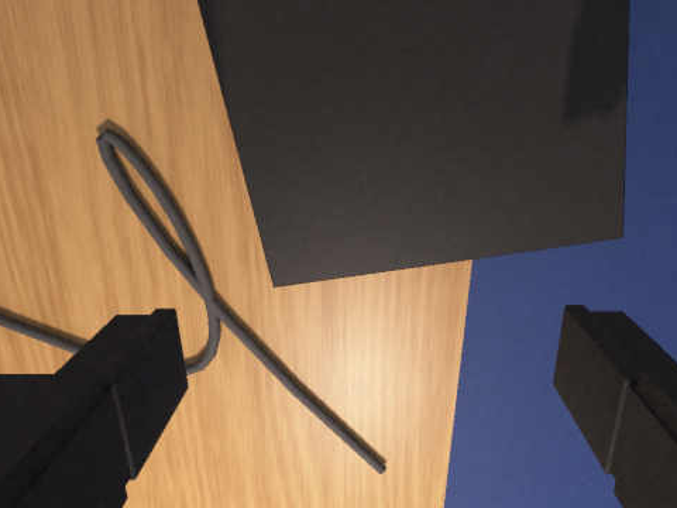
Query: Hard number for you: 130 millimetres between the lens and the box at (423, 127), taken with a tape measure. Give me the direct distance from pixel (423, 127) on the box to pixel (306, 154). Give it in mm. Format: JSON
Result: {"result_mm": 33}
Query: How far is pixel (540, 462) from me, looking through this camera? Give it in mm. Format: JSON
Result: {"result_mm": 243}
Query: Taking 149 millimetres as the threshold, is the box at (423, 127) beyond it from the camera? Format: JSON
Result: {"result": false}
